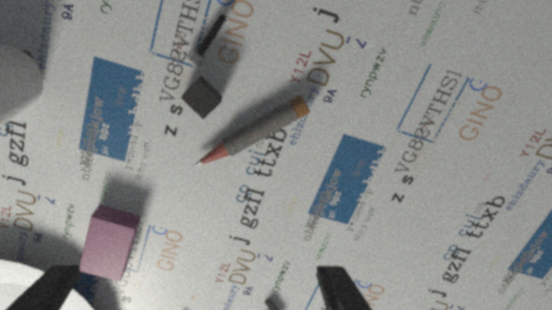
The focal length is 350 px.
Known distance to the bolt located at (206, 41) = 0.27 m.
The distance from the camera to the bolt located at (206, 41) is 0.27 m.
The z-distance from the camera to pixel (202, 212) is 0.34 m.
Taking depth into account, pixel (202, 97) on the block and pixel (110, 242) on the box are 0.169 m apart.
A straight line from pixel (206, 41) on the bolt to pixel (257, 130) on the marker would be 0.084 m long.
